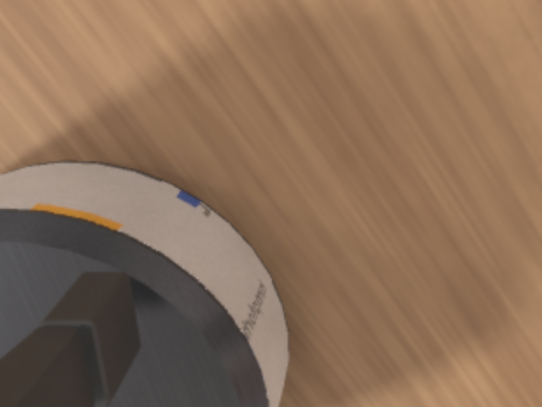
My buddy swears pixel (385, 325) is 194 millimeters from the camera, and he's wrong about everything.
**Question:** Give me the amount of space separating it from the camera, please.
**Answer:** 167 millimeters.

